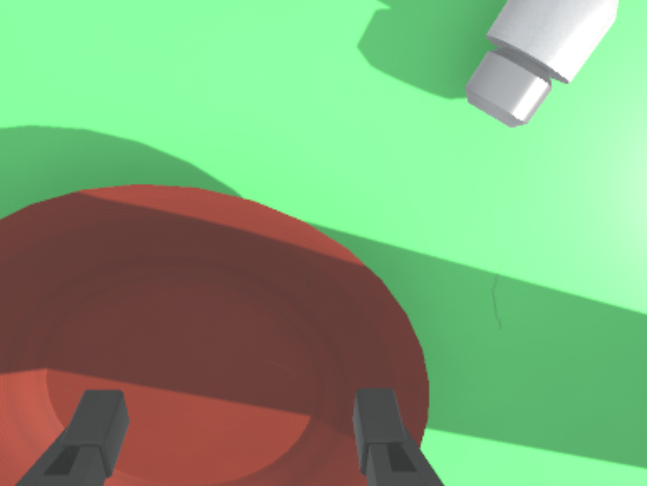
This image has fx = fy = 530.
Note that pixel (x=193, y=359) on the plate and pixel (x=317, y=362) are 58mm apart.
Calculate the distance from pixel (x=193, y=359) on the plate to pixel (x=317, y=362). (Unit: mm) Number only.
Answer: 58
